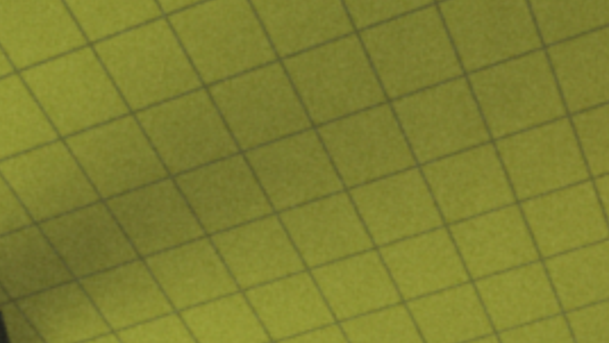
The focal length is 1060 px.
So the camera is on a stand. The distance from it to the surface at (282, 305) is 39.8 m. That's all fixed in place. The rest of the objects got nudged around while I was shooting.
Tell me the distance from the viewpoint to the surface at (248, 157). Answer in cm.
About 36.5cm.

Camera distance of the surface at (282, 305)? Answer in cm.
That 39.8 m doesn't fit this picture. I'd estimate 39.8cm.

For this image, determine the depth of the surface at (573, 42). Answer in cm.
About 33cm.

